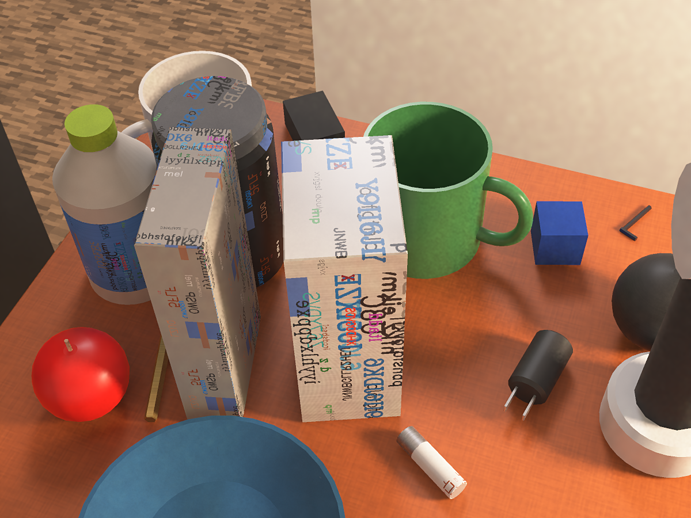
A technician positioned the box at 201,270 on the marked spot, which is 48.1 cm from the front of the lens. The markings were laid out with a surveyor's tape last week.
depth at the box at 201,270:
48.1 cm
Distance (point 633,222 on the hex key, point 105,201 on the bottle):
38.7 cm
